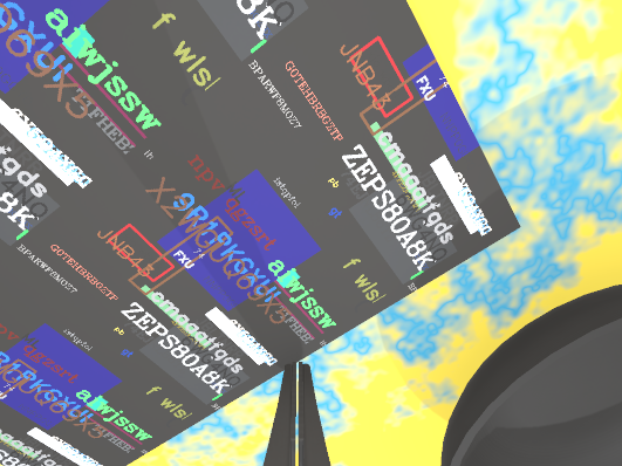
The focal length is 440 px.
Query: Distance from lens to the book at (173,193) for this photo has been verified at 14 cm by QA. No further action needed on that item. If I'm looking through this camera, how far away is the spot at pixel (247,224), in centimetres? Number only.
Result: 14.8
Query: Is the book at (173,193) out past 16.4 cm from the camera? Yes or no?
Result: No
